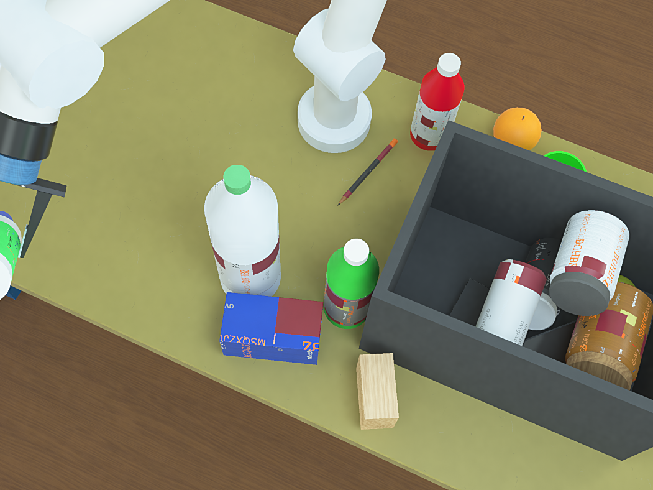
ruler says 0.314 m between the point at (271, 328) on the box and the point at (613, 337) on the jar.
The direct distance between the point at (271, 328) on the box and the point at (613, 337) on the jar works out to 0.314 m.
